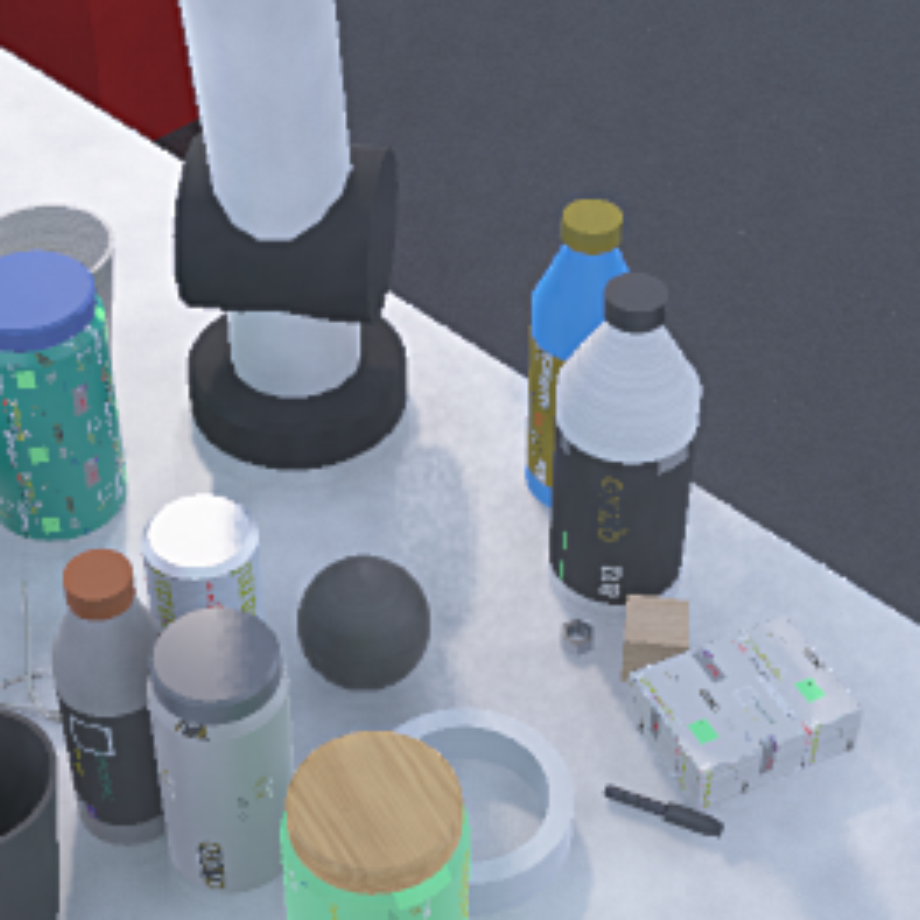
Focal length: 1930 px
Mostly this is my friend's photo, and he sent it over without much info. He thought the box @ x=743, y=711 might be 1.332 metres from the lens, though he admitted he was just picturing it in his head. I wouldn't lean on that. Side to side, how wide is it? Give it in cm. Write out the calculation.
Distance from the camera ≈ 91.4 cm
Endpoints: (653, 746), (831, 675)
Apparent size = √((831 - 653)² + (746 - 675)²) = 192 px
Actual size = distance from the camera × apparent size / focal length = 91.4 × 192 / 1930 = 9.1 cm
